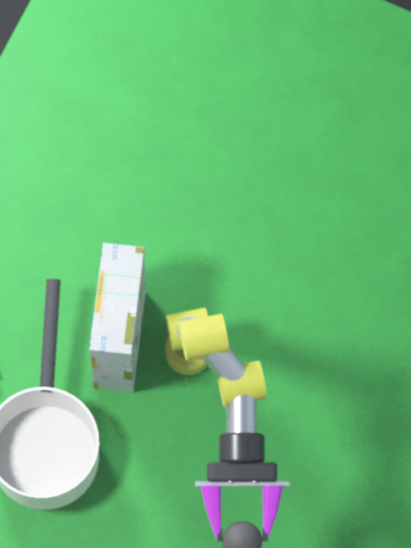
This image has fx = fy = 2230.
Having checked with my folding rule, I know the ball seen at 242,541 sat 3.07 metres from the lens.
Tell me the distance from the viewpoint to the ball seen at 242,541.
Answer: 3.07 metres
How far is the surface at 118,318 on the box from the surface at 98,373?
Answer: about 0.14 metres
